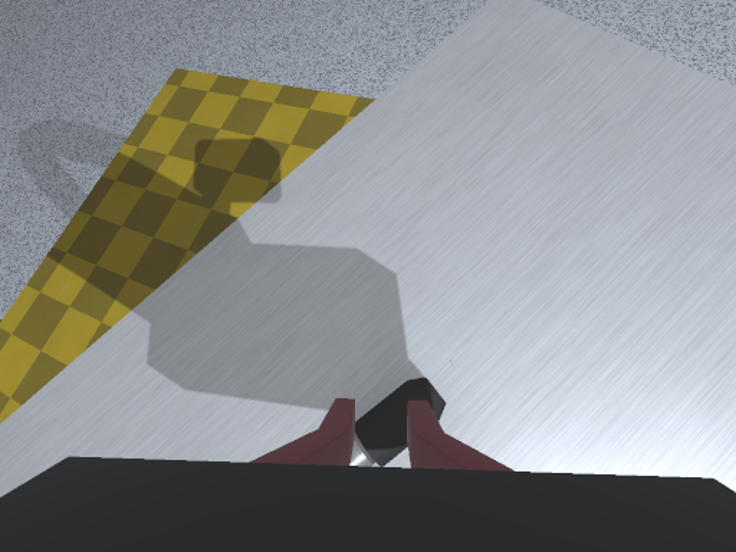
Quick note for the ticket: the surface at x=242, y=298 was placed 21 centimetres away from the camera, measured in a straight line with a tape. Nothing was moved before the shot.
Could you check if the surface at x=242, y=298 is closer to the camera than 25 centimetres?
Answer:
Yes
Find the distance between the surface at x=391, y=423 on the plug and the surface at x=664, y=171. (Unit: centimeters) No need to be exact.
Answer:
18 centimetres
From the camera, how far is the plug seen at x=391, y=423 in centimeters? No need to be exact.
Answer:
15 centimetres
